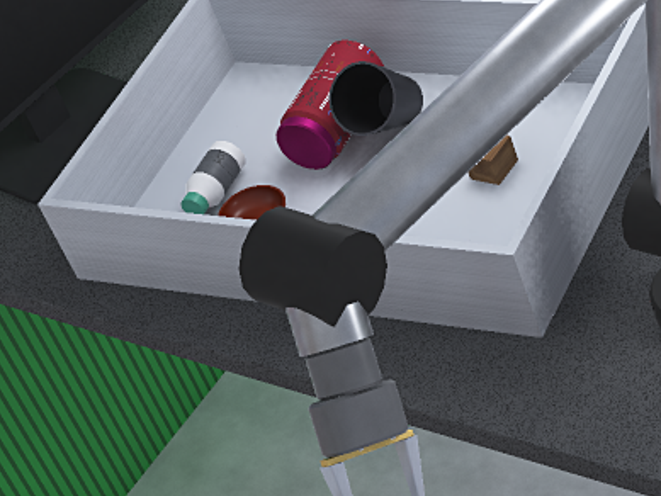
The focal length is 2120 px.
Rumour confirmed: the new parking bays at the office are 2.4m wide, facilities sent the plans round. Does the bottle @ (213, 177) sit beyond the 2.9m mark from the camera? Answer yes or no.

no

